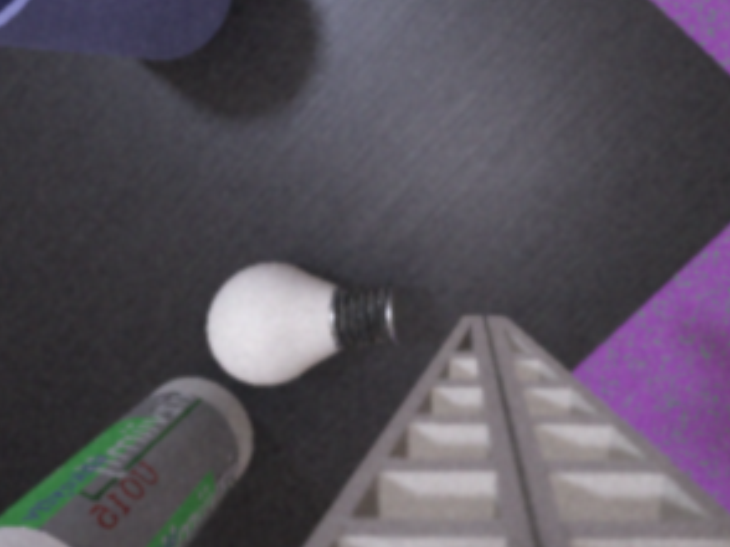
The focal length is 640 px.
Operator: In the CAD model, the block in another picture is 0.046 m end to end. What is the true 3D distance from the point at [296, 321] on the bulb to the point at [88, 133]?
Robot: 0.146 m
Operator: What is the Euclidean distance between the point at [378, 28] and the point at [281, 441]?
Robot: 0.203 m
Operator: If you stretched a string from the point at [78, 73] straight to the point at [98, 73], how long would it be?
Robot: 0.01 m
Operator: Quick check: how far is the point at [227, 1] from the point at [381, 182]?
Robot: 0.108 m
